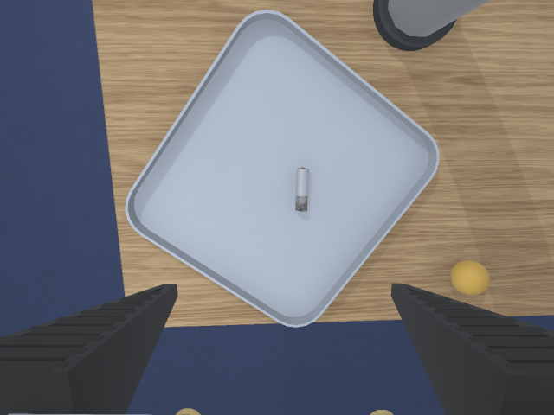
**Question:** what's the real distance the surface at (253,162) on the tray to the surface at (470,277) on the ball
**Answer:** 294mm.

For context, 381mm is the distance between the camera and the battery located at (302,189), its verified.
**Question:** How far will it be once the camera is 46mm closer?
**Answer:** 335mm.

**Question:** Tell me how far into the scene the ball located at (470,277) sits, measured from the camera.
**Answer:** 392mm.

